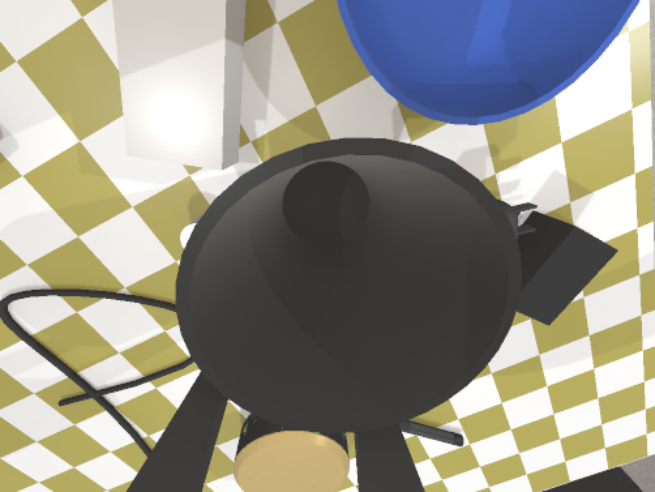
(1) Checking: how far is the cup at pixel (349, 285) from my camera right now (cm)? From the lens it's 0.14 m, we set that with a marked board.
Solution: 14
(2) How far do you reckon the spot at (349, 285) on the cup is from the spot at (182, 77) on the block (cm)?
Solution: 11.3
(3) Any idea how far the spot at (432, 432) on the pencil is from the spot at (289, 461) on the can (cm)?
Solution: 12.4
